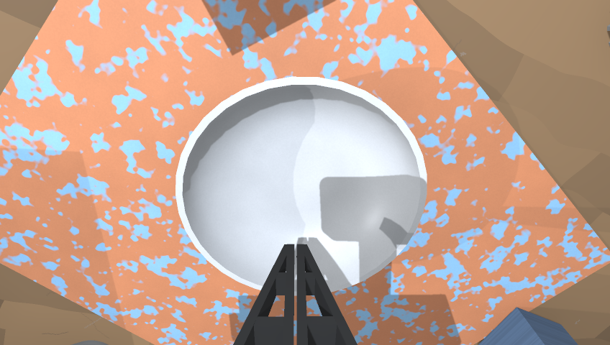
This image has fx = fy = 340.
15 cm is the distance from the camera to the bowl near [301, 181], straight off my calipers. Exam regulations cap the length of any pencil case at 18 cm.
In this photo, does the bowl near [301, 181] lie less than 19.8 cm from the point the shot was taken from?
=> yes
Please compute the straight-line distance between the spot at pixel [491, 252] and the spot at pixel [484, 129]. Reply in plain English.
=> I get 6.9 cm.
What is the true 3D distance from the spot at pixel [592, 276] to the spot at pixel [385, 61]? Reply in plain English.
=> 16.9 cm
